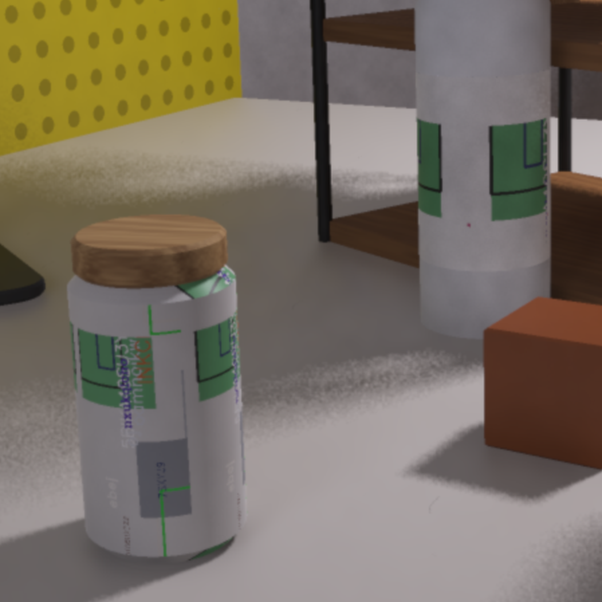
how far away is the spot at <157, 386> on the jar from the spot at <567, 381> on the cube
Measured in 3D, the distance from the spot at <567, 381> on the cube to the spot at <157, 386> on the jar is 197 millimeters.
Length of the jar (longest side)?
Along its longest axis, the jar measures 136 millimeters.
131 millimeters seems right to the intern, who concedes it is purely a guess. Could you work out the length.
The true length of the jar, not its pixel size, is 136 millimeters.
